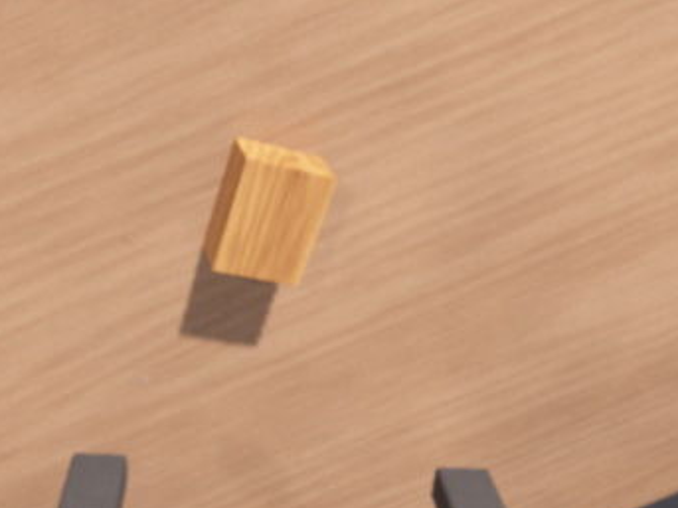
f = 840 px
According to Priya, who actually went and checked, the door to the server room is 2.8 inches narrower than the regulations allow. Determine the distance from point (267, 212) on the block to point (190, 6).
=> 2 inches.
